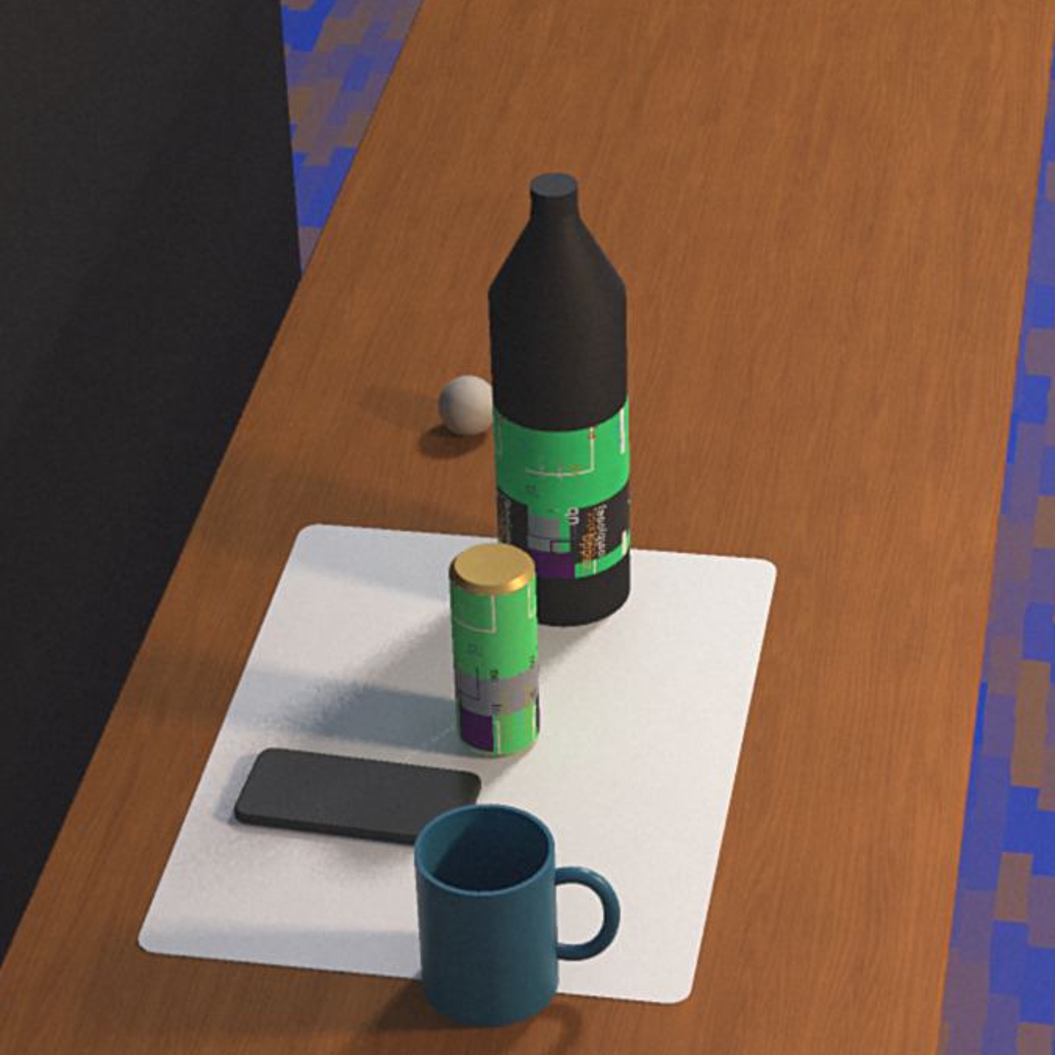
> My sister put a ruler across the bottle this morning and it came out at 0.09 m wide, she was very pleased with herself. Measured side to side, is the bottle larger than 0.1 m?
no
